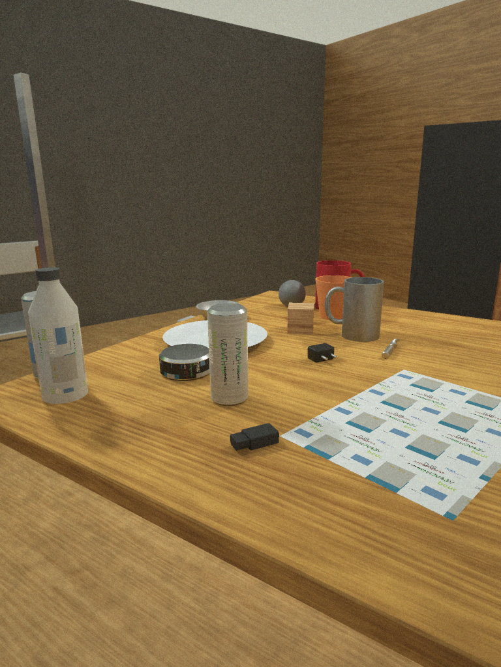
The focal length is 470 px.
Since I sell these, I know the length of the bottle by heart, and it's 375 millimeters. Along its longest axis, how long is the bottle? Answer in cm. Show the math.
Actual size = 37.5 cm (as stated)
There's nothing to calculate: the length is 37.5 cm.
